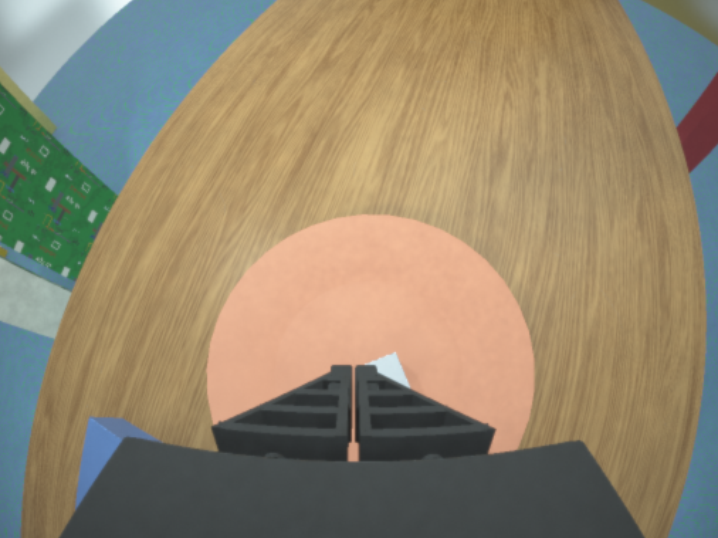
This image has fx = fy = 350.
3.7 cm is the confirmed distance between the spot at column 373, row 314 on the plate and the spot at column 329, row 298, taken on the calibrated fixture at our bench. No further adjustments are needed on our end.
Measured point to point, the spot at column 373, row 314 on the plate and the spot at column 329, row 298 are 3.7 cm apart.
